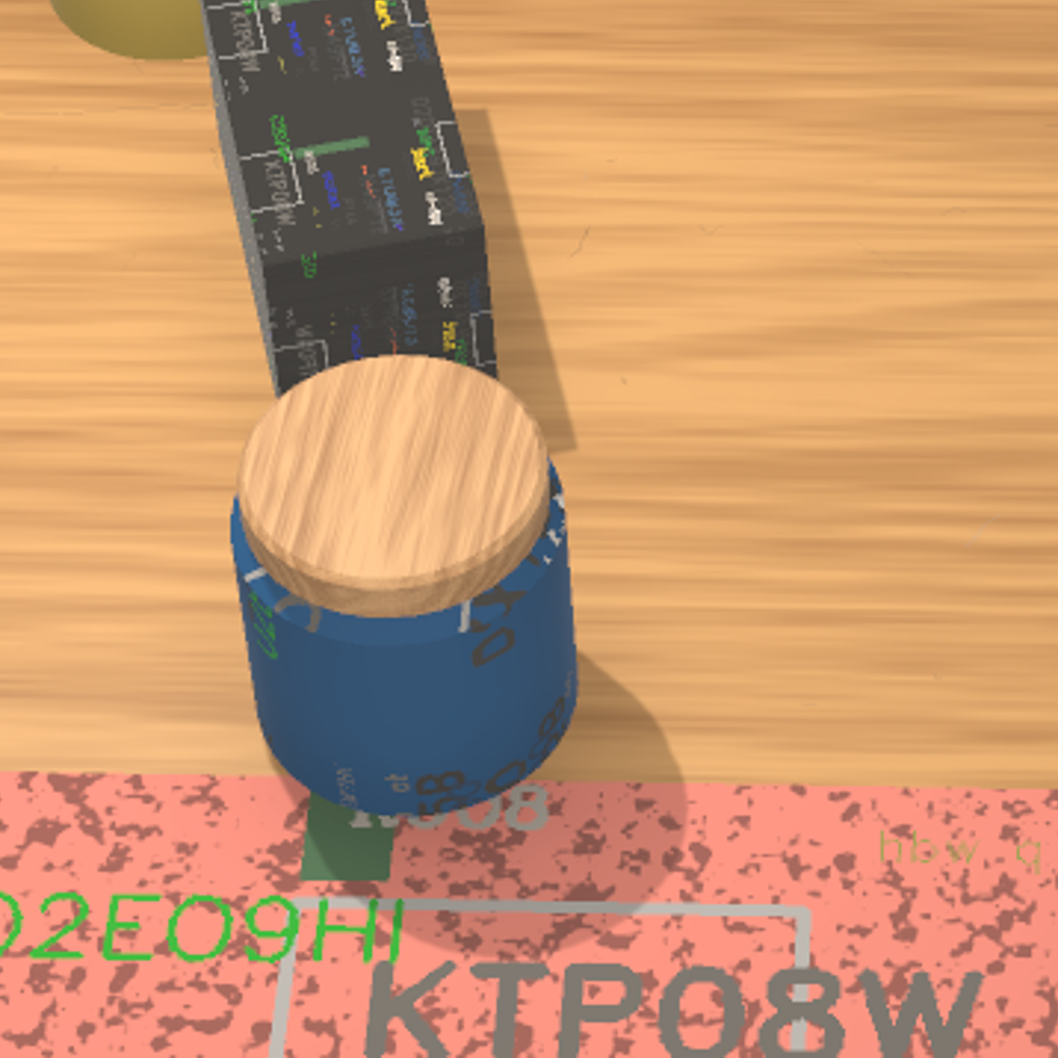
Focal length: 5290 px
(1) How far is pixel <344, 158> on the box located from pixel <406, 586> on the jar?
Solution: Around 0.6 ft
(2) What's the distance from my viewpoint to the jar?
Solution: Around 4.3 ft
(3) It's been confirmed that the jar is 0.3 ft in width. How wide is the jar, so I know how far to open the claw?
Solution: 0.3 ft
